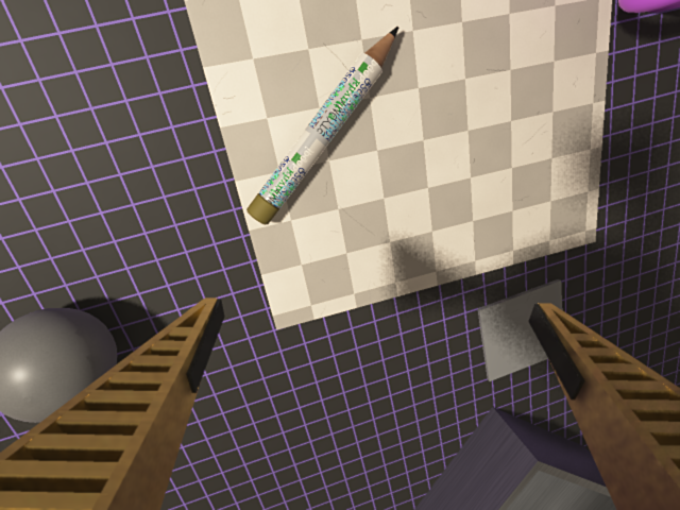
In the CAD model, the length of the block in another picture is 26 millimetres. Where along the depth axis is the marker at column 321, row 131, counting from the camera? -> 209 millimetres
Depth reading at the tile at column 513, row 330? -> 302 millimetres
